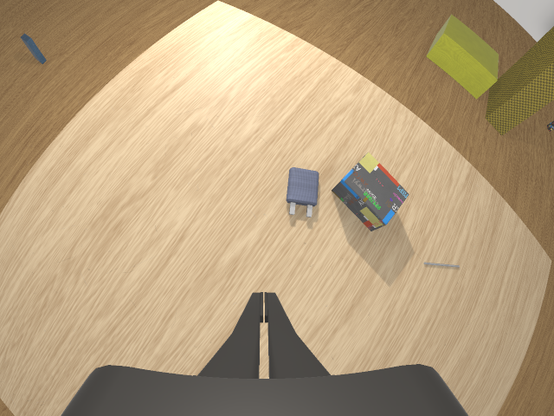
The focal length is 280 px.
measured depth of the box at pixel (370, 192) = 329 mm
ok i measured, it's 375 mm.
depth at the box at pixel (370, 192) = 375 mm
